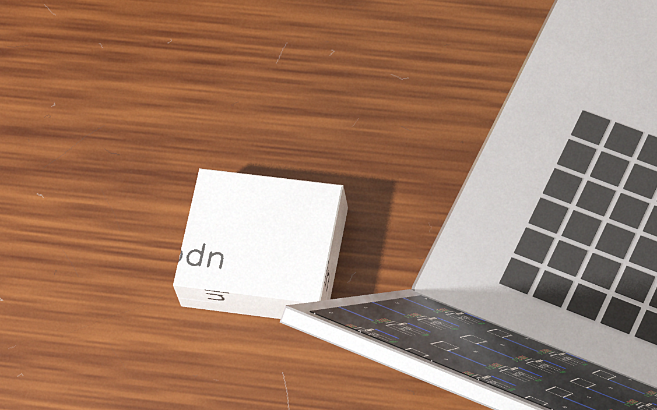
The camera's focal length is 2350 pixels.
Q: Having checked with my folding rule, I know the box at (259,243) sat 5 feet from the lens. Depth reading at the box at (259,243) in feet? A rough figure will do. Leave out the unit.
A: 5
